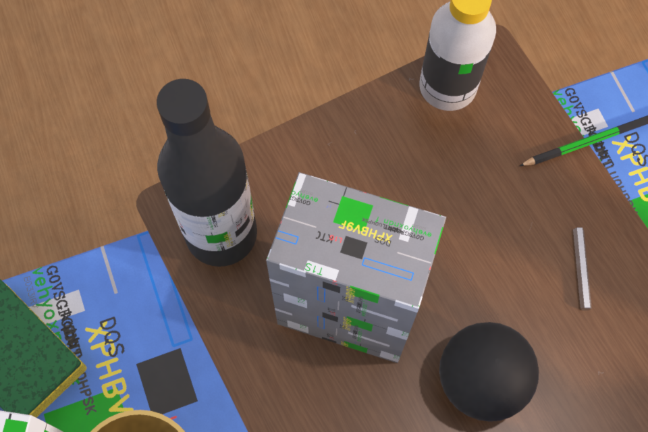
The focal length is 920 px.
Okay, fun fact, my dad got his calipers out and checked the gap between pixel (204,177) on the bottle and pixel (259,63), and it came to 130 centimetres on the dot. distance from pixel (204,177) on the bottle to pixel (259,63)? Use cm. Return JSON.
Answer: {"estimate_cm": 130}
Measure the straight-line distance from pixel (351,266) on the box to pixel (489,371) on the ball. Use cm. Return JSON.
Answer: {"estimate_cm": 14.6}
